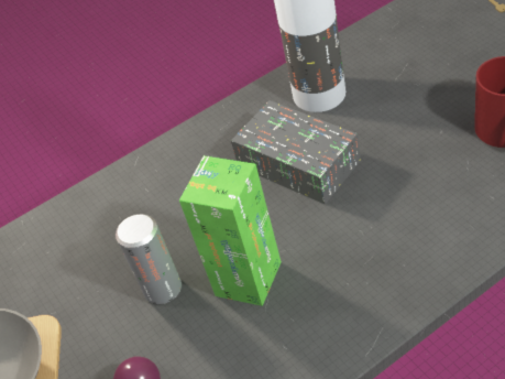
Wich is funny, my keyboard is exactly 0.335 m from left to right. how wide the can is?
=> 0.051 m
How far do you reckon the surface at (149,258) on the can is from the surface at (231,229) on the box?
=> 0.133 m
